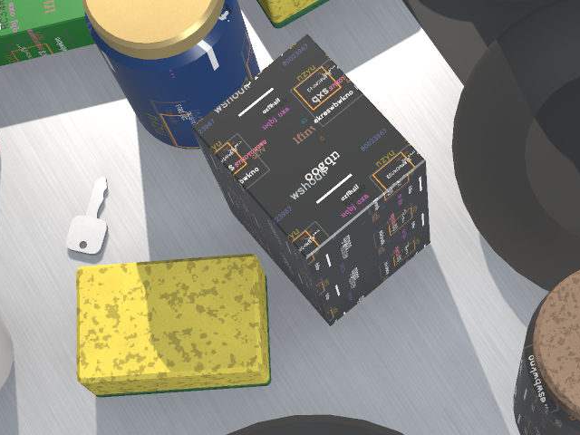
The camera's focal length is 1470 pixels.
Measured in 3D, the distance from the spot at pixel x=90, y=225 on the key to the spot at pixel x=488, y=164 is 201 mm.
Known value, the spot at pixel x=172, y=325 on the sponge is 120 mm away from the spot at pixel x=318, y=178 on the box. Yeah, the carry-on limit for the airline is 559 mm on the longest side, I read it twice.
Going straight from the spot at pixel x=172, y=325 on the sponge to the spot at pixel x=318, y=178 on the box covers 120 mm.
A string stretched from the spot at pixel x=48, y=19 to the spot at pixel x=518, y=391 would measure 303 mm.
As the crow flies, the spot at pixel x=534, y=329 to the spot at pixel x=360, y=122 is 113 mm.
